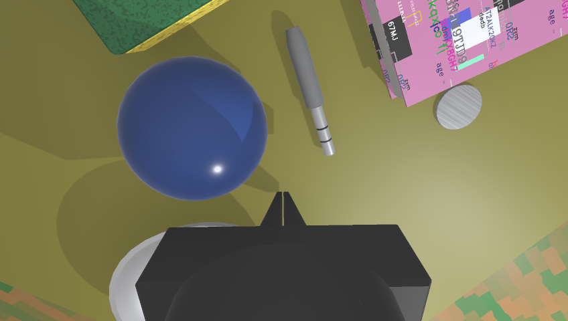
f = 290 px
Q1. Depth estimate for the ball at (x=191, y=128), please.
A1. 95 millimetres

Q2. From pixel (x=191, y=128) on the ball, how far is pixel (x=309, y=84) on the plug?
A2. 67 millimetres

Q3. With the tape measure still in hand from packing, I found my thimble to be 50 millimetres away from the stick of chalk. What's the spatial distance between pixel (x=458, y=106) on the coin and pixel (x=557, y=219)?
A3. 122 millimetres

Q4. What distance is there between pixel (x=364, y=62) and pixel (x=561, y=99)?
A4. 117 millimetres

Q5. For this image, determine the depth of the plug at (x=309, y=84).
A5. 140 millimetres

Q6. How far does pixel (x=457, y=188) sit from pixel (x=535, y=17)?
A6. 99 millimetres

